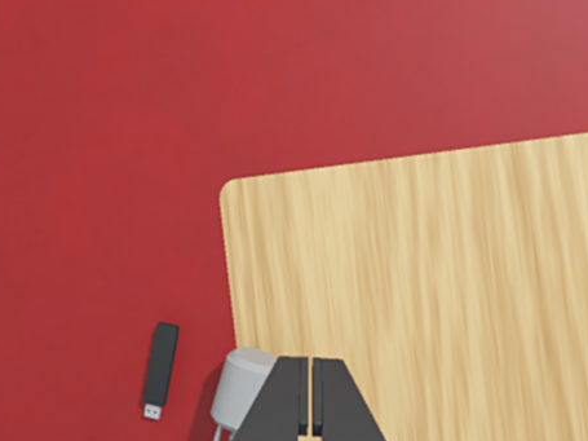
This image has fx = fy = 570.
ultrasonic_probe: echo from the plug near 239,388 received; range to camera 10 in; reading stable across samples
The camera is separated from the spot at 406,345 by 11 in.
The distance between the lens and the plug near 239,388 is 10 in.
